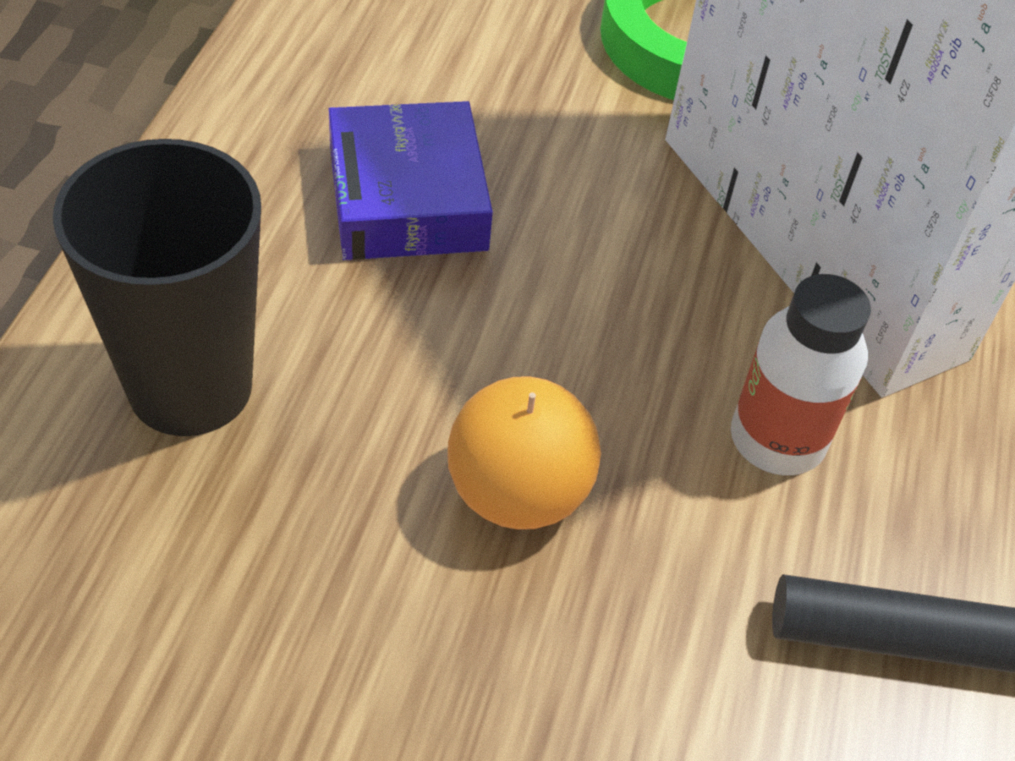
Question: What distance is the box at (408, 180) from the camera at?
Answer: 63.5 centimetres.

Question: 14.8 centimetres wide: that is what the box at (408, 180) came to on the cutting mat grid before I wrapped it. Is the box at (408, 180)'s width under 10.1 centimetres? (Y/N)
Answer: N.

